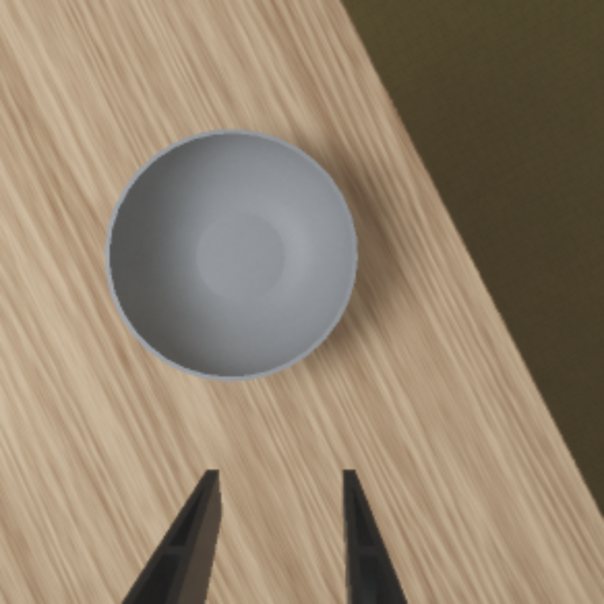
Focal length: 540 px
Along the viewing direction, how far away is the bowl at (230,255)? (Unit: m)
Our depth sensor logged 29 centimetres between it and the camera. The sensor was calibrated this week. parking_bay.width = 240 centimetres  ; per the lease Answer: 0.29 m.
